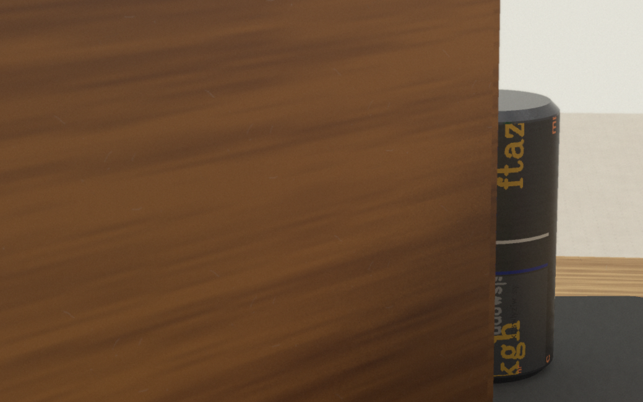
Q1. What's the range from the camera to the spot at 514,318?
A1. About 67.6 centimetres.

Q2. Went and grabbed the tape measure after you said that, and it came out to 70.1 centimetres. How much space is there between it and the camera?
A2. 70.1 centimetres.

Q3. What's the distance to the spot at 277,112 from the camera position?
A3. About 50.4 centimetres.

